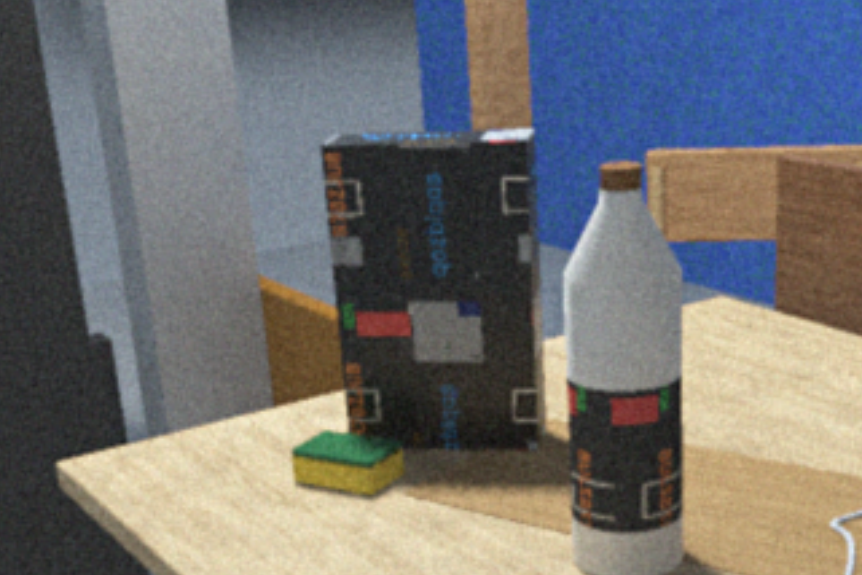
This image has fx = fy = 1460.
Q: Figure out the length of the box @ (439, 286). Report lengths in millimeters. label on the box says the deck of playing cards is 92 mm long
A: 296 mm
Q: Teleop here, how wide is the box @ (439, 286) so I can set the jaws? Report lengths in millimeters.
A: 189 mm
